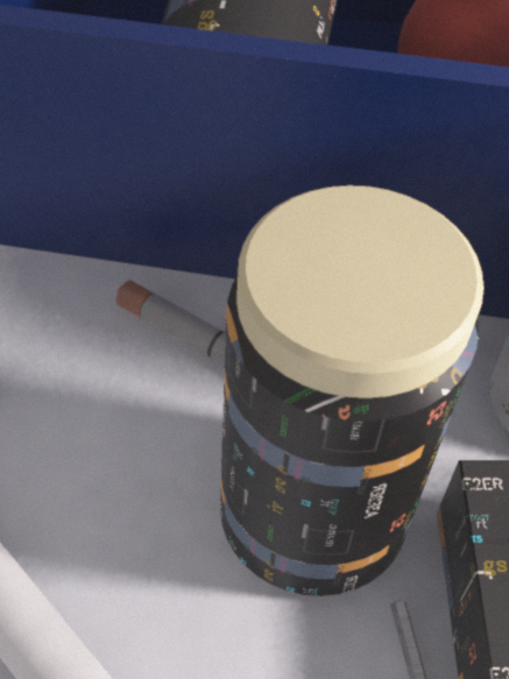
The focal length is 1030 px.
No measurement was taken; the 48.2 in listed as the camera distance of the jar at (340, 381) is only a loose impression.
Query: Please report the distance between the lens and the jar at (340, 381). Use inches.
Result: Looks like 10.5 in.
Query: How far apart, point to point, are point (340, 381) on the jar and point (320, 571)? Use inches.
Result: Somewhere around 4.3 in.
